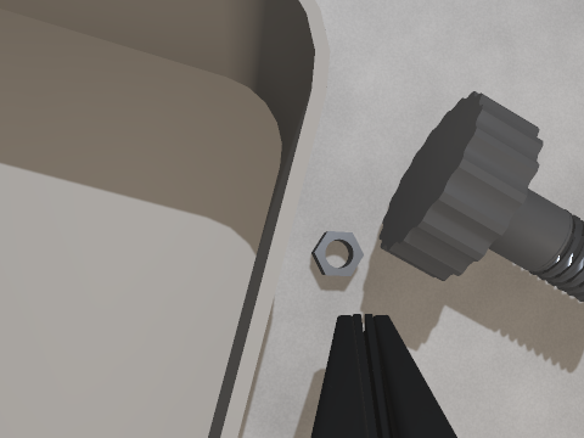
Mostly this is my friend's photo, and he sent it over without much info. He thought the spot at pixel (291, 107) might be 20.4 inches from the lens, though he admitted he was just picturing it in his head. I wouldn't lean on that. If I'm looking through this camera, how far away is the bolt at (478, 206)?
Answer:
4.2 inches
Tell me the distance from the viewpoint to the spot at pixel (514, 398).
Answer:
5.9 inches
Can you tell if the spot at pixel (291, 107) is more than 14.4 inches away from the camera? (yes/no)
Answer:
no
